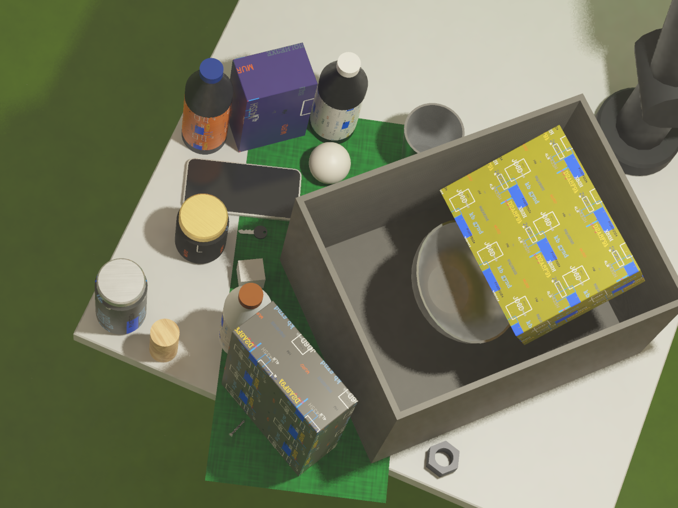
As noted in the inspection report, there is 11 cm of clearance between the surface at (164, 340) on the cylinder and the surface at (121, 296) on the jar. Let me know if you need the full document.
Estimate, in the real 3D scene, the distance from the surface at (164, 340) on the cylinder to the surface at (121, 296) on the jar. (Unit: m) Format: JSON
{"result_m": 0.11}
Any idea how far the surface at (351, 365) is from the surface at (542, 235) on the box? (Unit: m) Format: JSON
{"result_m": 0.36}
